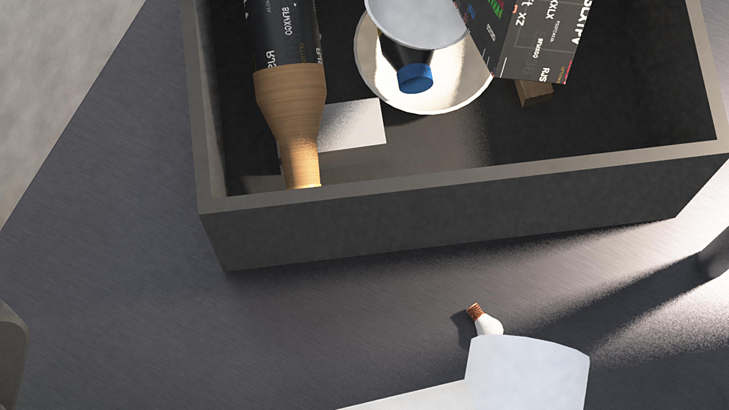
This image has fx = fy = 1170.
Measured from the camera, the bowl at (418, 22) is 97.9 centimetres away.
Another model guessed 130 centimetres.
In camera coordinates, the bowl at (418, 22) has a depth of 97.9 centimetres.
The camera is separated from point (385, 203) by 88.4 centimetres.
